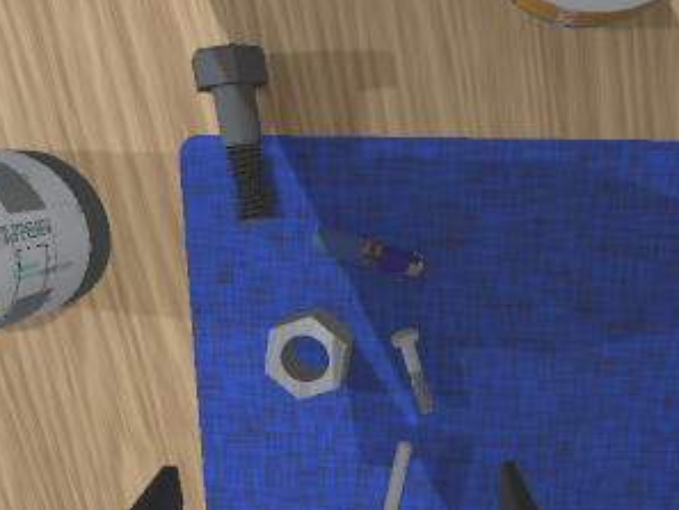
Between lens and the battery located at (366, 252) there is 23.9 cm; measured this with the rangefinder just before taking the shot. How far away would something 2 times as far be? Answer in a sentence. Going by the figure you gave, it's 47.8 cm.
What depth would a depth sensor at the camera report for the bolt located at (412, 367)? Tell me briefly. 24.5 cm from the camera.
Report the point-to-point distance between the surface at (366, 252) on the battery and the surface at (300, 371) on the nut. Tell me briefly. 6.1 cm
